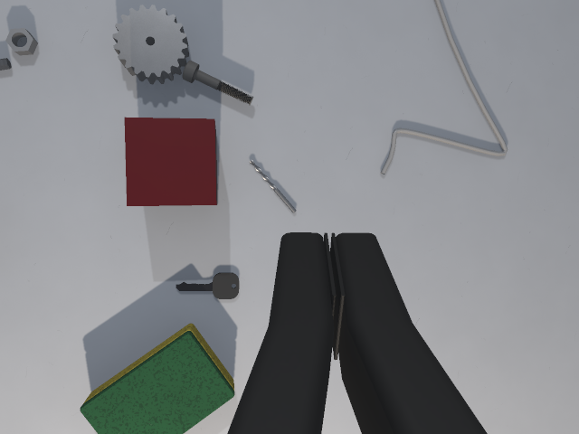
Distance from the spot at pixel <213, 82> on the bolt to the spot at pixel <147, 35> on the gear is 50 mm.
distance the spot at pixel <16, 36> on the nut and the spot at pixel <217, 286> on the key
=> 212 mm
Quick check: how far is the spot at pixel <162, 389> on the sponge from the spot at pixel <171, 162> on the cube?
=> It comes to 149 mm.
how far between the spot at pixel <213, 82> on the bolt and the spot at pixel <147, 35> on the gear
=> Based on your figure, 50 mm.
